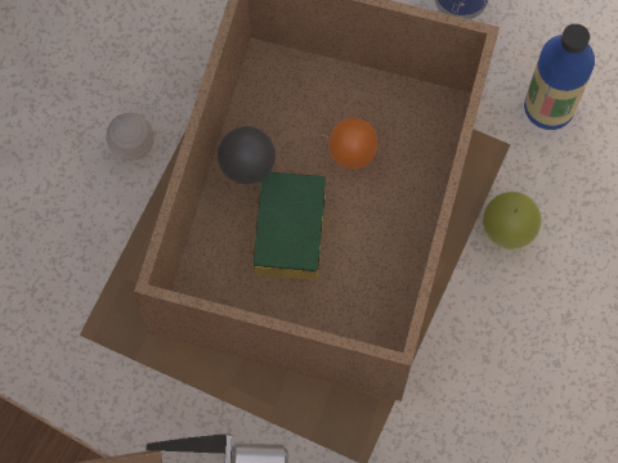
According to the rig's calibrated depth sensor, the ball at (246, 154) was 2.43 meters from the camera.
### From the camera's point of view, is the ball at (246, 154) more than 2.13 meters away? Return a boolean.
True

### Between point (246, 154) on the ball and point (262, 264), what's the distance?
Straight line: 0.17 meters.

